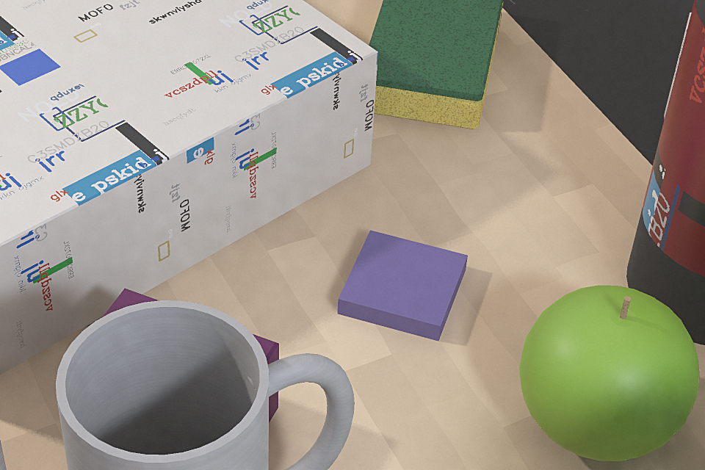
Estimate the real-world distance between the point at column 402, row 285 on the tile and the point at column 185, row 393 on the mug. 148mm
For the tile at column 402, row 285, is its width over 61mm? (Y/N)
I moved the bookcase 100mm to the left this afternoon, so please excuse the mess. N
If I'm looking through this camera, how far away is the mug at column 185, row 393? 509mm
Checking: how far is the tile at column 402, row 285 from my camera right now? 627mm
